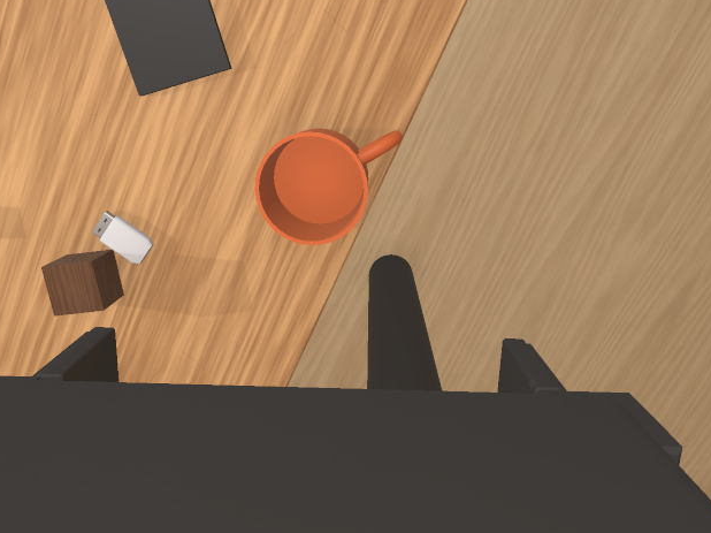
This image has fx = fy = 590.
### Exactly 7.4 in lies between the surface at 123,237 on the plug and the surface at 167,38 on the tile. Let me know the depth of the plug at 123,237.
approximately 22.5 in

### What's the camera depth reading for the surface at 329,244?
approximately 22.8 in

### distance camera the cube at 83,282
approximately 21.4 in

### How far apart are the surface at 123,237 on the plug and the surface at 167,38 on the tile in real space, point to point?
7.4 in

